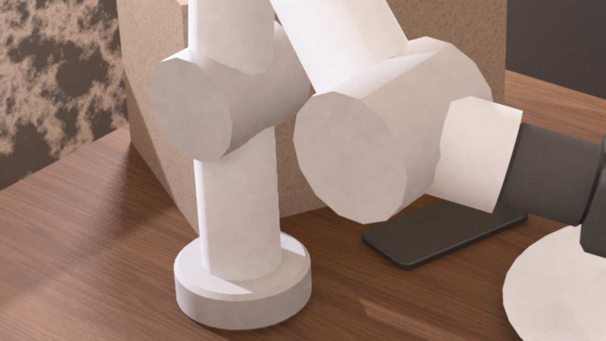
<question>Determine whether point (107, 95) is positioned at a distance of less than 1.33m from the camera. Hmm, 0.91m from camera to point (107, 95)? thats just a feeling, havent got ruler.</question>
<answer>no</answer>
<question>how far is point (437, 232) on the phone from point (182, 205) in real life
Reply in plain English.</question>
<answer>The straight-line distance between point (437, 232) on the phone and point (182, 205) is 0.23m.</answer>
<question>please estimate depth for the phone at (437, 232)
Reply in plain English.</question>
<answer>The camera sees the phone at (437, 232) at a depth of 1.4m.</answer>
